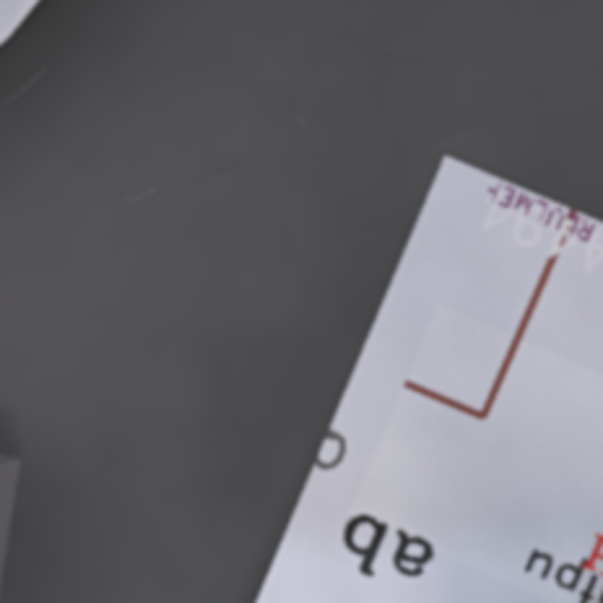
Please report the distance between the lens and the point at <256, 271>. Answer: 19.5 cm
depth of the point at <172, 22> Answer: 20.2 cm
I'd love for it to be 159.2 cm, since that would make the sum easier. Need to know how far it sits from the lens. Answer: 20.2 cm
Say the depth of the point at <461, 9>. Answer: 19.3 cm
